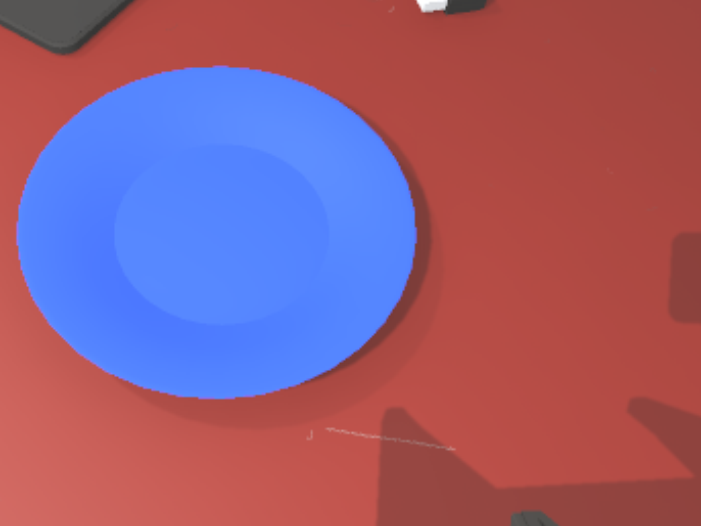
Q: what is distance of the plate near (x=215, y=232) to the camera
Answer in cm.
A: 32.2
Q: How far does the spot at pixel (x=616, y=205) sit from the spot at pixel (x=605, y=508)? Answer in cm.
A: 15.7
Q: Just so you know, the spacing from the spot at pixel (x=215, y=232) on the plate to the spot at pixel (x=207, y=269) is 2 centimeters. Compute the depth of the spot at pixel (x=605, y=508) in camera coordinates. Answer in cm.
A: 28.7
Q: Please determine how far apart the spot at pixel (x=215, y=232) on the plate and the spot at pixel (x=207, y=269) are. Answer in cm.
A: 2
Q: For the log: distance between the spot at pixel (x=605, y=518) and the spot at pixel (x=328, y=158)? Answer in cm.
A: 20.1
